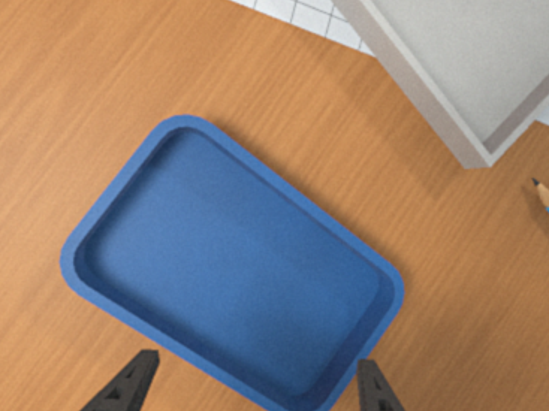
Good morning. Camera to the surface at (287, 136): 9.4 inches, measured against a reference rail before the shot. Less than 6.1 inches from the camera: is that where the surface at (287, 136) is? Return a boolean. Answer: False
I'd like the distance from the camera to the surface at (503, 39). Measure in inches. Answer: 10.1
